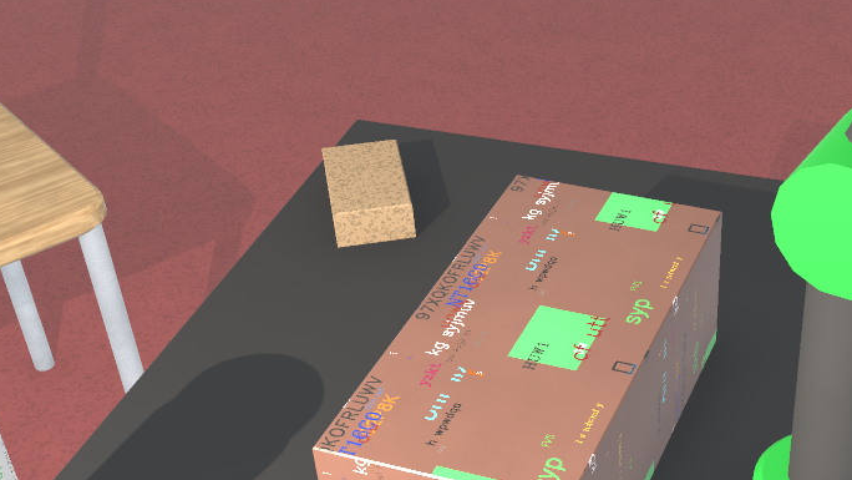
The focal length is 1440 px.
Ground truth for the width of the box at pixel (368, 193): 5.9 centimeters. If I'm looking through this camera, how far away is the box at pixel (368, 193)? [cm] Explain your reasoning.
Physical size ≈ 5.9 cm (your figure)
Endpoints: (330, 198), (407, 186)
Apparent size = √((407 - 330)² + (198 - 186)²) = 78 px
Distance = focal length × physical size / apparent size = 1440 × 5.9 / 78 = 108.9 cm
